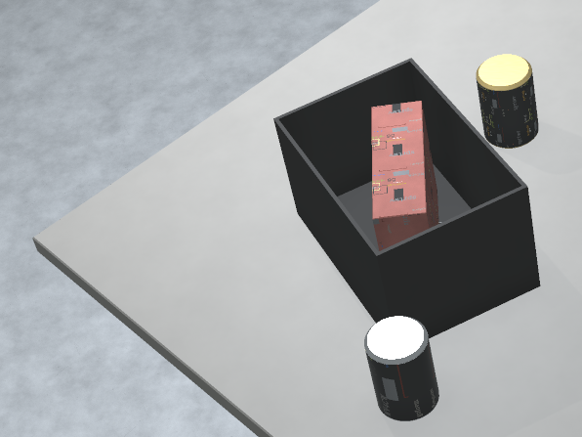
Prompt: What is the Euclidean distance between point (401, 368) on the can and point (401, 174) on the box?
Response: 26cm

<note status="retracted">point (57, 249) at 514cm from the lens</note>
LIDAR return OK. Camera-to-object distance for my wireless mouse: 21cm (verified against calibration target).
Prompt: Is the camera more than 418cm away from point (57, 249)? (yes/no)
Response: no

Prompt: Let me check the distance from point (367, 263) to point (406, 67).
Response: 32cm

